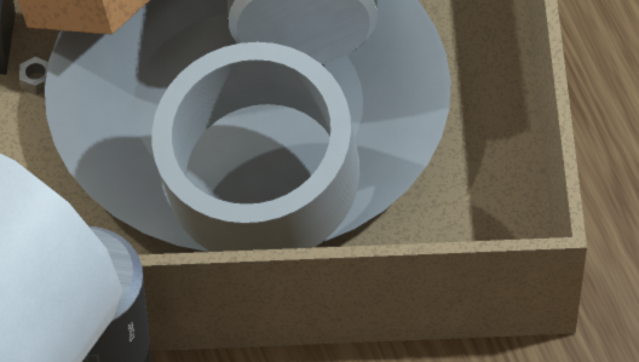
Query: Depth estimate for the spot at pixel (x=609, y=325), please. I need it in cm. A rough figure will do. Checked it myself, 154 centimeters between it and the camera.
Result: 154 centimeters.
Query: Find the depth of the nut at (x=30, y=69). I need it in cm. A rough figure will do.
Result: Roughly 163 centimeters.
